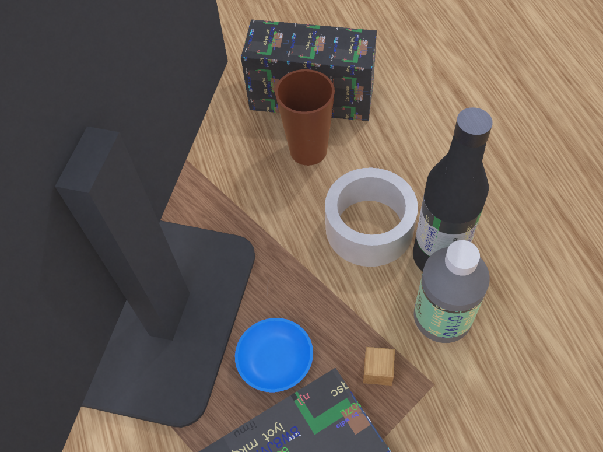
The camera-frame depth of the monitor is 49.2 centimetres.
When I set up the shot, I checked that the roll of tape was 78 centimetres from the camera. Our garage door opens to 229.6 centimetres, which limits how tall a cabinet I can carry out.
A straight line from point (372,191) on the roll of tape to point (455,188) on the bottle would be 18.2 centimetres long.
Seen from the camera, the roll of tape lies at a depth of 78 centimetres.
